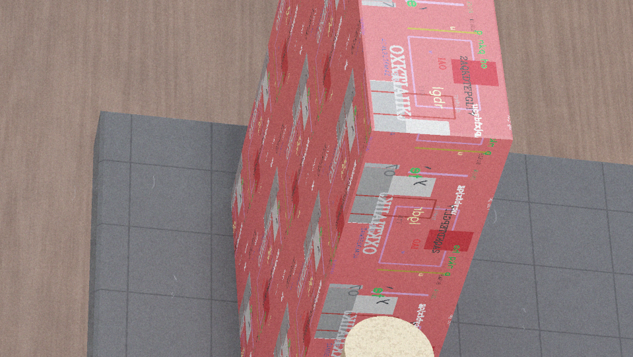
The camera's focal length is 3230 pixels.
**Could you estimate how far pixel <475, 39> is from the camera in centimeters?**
121.7 cm.

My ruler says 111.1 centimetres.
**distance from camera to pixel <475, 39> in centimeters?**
111.1 cm.

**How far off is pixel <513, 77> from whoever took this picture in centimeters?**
261.7 cm.

